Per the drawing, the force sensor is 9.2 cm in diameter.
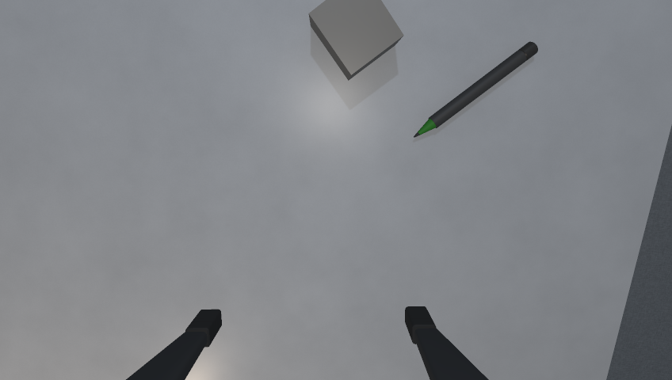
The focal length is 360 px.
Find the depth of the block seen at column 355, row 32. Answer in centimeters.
22 centimetres

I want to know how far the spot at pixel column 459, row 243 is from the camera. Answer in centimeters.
27.8 centimetres

